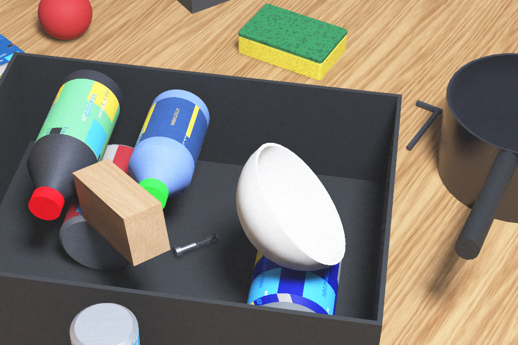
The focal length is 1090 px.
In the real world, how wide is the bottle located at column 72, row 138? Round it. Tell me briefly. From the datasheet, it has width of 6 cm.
6 cm wide.
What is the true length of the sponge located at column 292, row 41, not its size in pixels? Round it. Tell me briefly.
11 cm end to end.
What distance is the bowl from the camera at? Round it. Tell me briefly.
94 cm from the camera.
